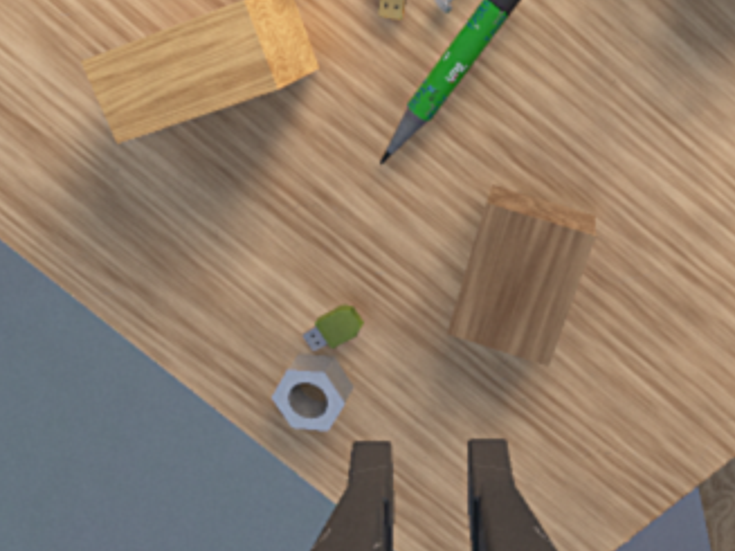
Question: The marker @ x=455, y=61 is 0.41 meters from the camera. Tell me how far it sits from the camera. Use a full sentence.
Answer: The marker @ x=455, y=61 has a depth from the camera of 0.41 meters.

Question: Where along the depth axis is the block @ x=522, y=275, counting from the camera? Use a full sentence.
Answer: In camera coordinates, the block @ x=522, y=275 has a depth of 0.425 meters.

